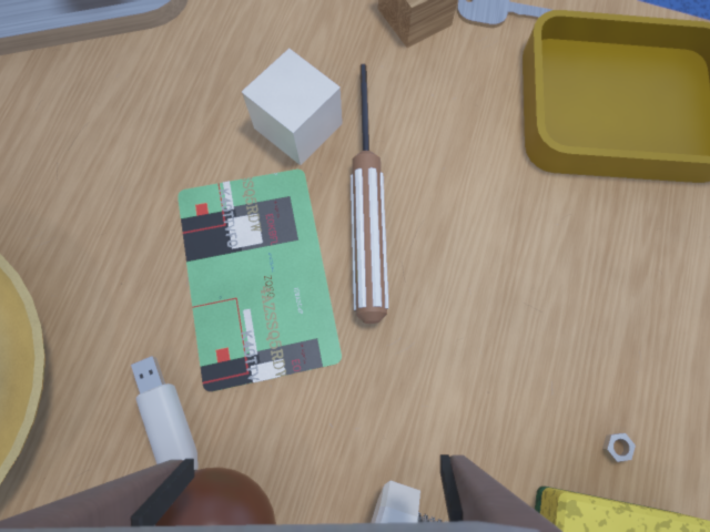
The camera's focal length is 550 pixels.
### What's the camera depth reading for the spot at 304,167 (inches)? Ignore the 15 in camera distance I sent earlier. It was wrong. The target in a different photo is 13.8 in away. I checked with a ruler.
9.6 in

